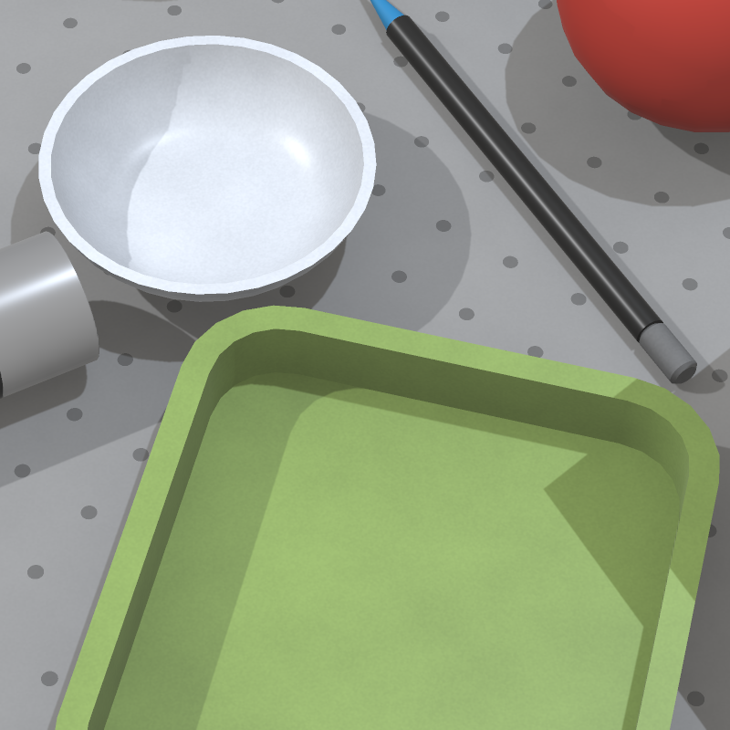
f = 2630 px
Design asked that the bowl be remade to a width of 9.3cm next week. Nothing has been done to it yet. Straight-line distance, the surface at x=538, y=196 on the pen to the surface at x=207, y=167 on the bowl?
About 8.4cm
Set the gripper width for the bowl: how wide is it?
About 8.2cm
